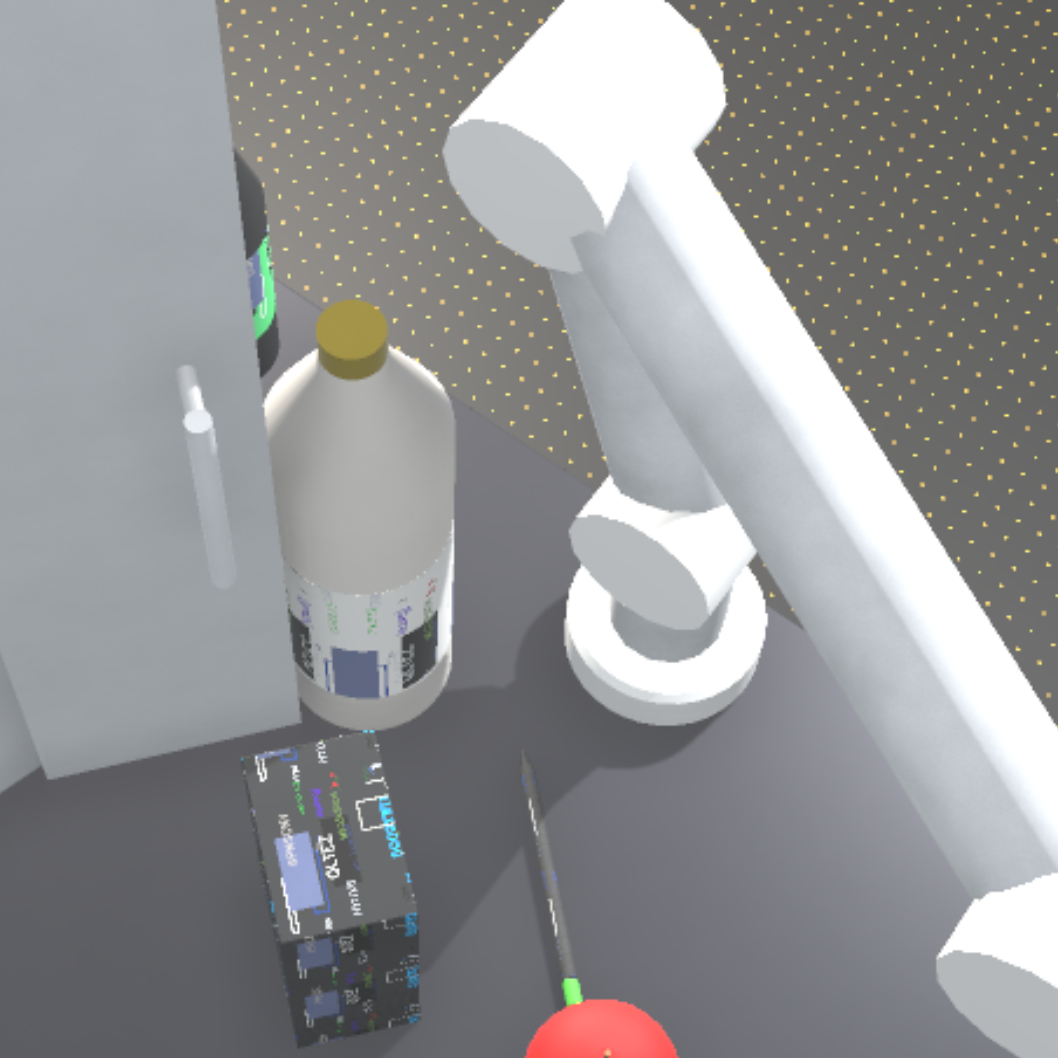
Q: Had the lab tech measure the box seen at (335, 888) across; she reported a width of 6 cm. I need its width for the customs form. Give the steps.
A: Real size ≈ 6.0 cm (your figure)
No estimate is needed, so the answer is 6.0 cm.
